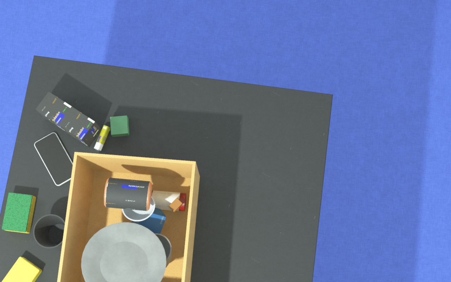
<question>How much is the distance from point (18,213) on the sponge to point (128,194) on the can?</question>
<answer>0.37 m.</answer>
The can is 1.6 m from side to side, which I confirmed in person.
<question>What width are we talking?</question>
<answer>It looks closer to 0.07 m, so I'd double-check that 1.6 m.</answer>
